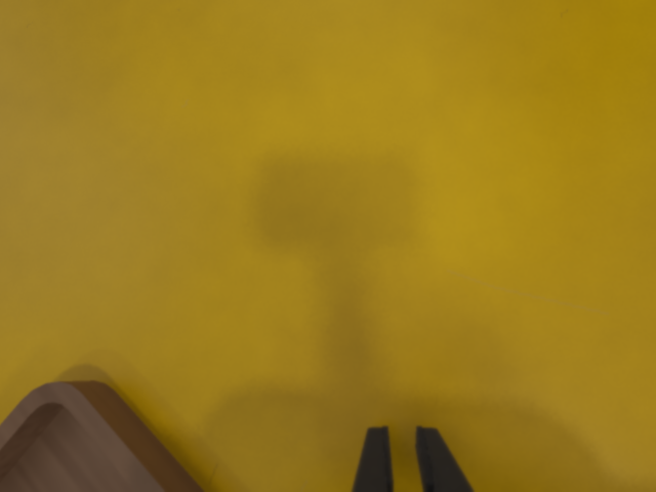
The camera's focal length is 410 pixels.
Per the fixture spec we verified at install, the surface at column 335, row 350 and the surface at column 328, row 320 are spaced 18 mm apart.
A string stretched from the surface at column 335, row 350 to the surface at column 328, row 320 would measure 18 mm.
